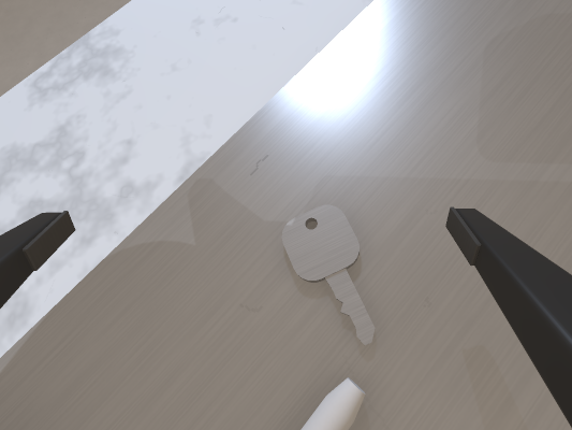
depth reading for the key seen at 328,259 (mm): 108
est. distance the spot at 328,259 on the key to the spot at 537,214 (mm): 65
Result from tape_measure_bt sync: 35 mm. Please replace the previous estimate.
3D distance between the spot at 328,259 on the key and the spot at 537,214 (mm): 35
